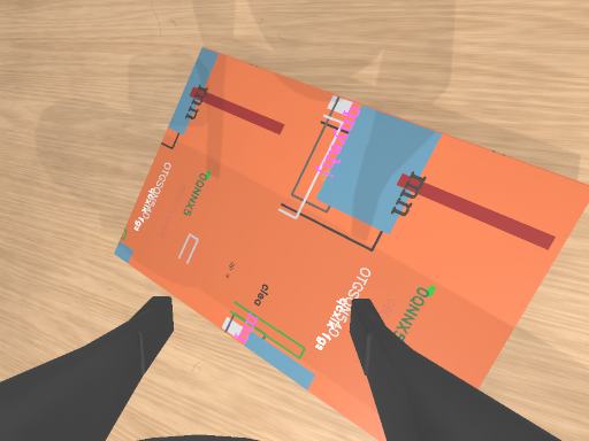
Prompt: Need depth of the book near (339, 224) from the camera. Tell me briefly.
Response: Somewhere near 16.2cm.

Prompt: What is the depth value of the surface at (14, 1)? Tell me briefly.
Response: Roughly 27.9cm.

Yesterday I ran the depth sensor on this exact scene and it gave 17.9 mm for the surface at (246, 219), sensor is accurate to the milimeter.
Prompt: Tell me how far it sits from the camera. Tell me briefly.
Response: That 17.9 mm doesn't fit this picture. I'd estimate 17.9cm.

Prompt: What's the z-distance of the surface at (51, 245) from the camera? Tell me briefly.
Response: About 25cm.

